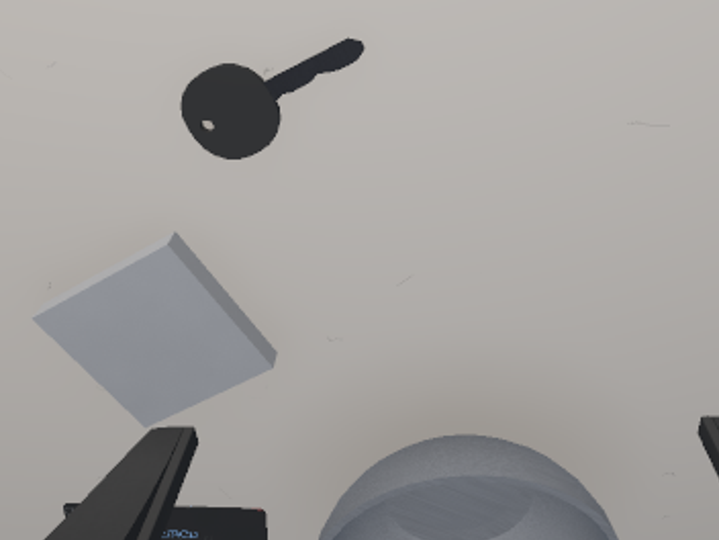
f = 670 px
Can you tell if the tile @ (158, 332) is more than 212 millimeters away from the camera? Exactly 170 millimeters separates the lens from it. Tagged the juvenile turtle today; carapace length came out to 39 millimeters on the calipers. no
